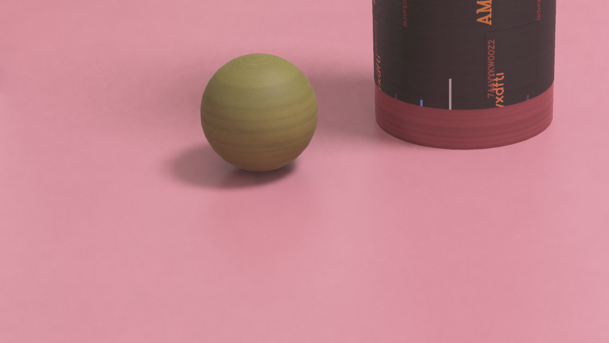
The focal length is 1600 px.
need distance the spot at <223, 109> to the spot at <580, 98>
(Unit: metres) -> 0.15
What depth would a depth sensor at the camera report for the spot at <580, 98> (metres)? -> 0.59
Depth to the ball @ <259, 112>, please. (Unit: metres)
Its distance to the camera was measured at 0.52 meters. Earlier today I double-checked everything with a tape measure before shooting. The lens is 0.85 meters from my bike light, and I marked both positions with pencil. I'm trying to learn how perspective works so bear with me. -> 0.52
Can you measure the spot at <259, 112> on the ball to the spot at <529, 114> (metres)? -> 0.1
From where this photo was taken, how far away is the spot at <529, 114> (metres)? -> 0.56
